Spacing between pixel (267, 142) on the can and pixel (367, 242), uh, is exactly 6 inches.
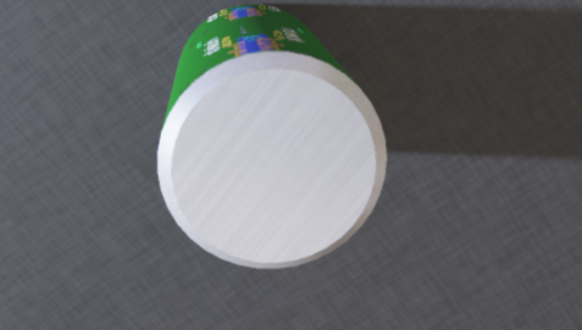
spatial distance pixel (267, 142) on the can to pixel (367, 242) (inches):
6
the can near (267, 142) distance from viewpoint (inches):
7
